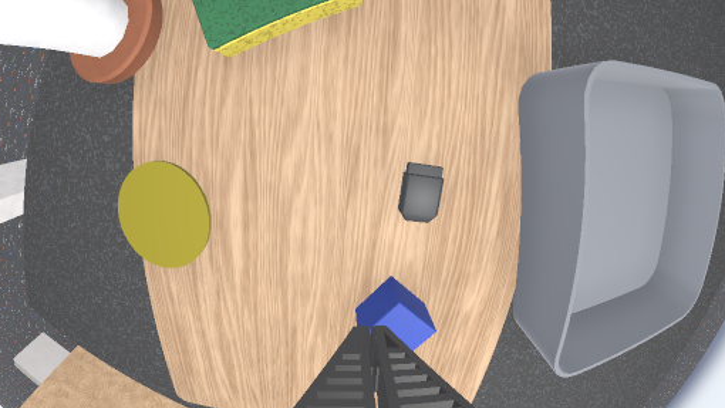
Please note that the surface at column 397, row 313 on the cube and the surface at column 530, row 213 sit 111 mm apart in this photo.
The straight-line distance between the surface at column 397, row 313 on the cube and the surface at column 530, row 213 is 111 mm.
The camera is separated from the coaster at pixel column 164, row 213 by 191 mm.
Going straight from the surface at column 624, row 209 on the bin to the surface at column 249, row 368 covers 350 mm.
